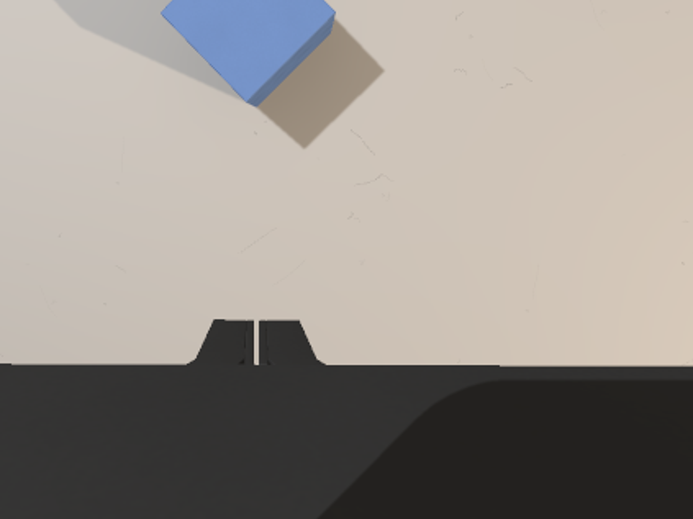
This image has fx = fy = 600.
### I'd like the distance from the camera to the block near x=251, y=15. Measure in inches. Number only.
8.2

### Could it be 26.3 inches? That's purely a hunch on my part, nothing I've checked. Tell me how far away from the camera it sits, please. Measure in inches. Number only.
8.2

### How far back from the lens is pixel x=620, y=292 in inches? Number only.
11.4

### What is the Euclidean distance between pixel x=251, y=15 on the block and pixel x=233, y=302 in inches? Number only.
5.2

